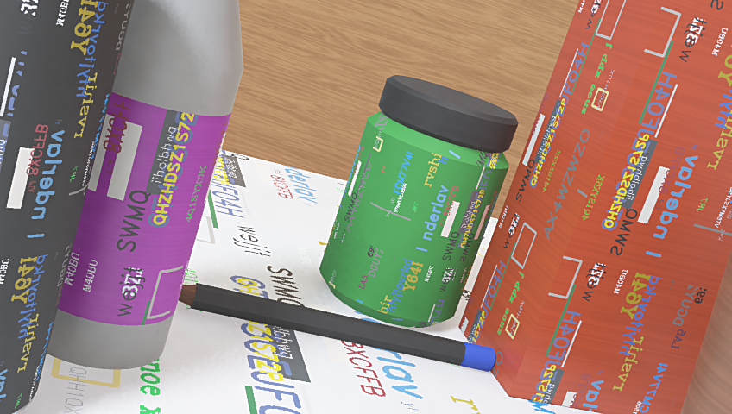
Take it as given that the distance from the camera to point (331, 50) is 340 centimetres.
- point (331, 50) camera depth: 340 centimetres
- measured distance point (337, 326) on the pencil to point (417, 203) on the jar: 6.7 centimetres
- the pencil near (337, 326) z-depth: 39.6 centimetres
